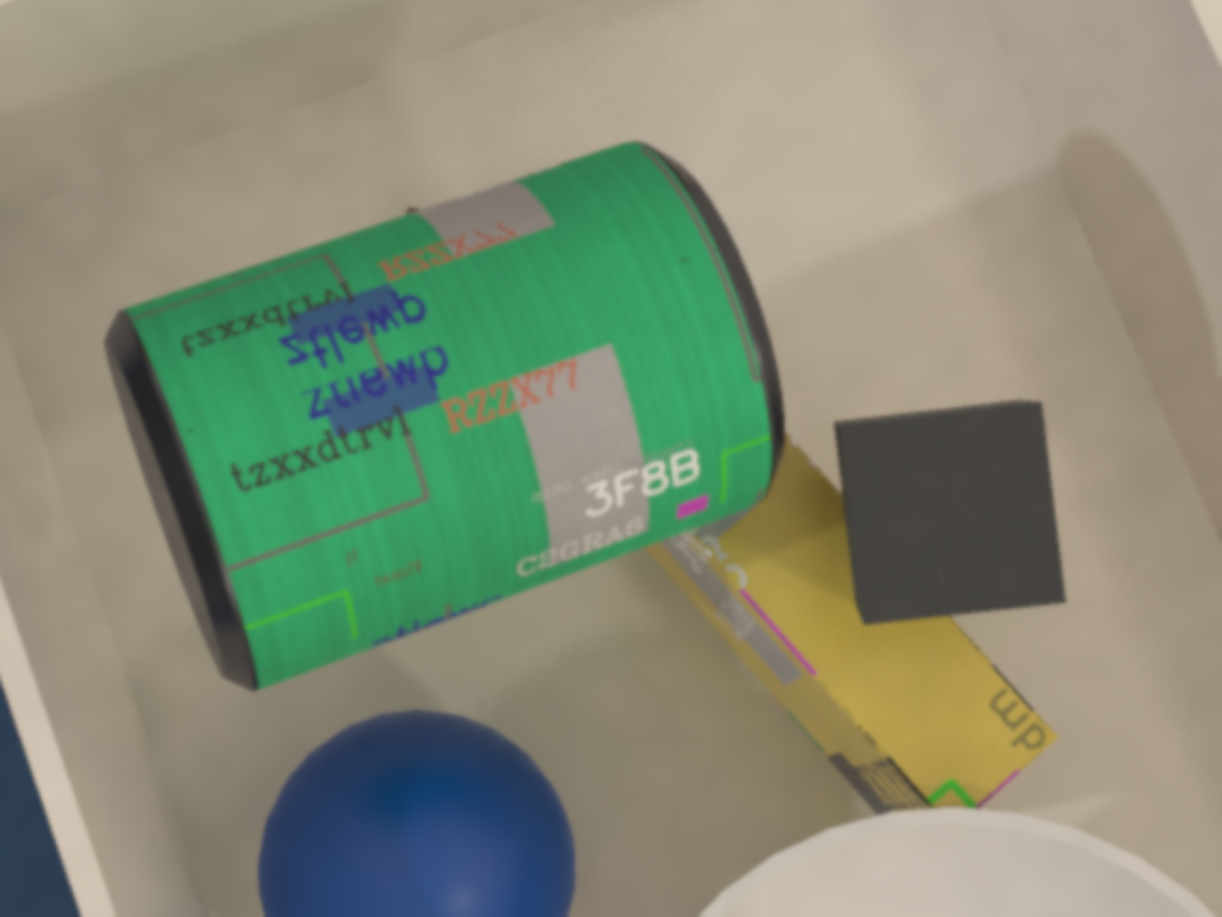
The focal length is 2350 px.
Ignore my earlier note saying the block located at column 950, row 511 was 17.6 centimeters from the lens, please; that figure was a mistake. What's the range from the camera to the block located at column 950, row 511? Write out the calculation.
True size: about 3.7 cm
Edge pixels: (847, 524), (1051, 500)
Size in the image = sqrt((1051 - 847)^2 + (524 - 500)^2) = 205 px
Distance = focal length * true size / size in the image = 2350 * 3.7 / 205 = 42.4 cm
